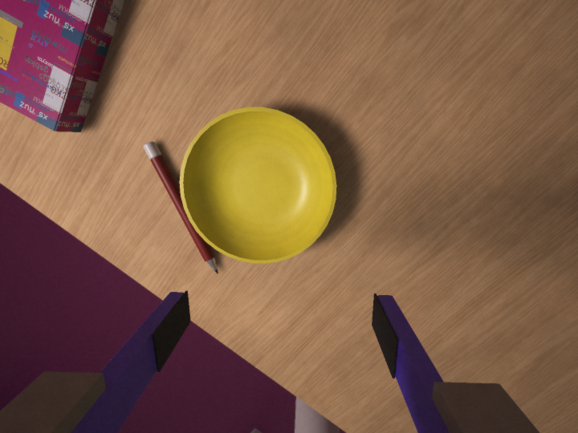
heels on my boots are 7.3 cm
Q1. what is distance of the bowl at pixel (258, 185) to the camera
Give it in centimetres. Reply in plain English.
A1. It's roughly 25.6 cm from the lens.

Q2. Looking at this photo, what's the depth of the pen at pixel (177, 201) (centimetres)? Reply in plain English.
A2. I'd estimate 25.8 cm.

